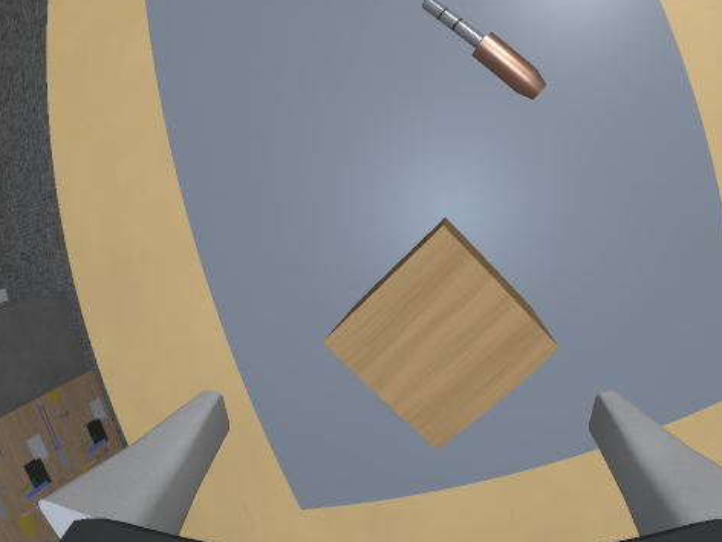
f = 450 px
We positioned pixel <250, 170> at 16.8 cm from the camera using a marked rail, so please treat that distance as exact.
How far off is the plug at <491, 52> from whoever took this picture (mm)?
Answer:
133 mm.
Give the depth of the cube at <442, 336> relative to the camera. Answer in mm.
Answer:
Depth: 117 mm.
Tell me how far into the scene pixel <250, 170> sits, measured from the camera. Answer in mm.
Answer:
That's 168 mm.
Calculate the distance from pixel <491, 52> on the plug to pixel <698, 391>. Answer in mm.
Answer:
I get 160 mm.
